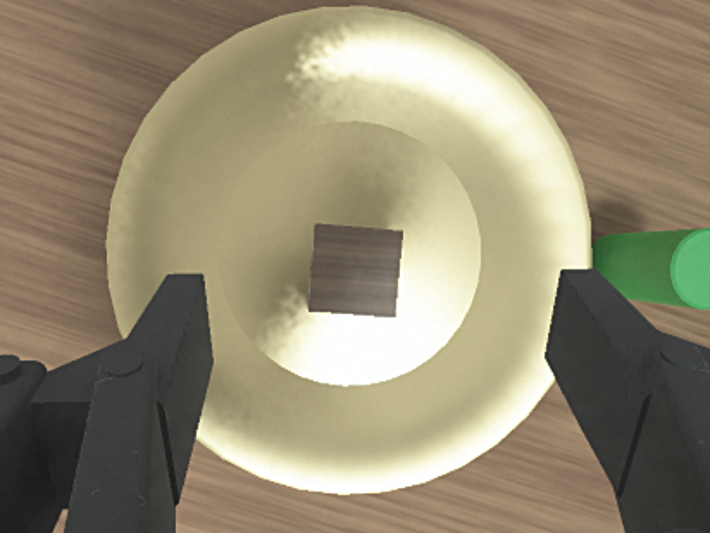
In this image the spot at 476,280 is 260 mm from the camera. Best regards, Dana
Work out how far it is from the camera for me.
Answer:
260 mm
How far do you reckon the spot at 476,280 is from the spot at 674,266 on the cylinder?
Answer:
75 mm
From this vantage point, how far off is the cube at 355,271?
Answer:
226 mm
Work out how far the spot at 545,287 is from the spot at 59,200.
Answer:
189 mm
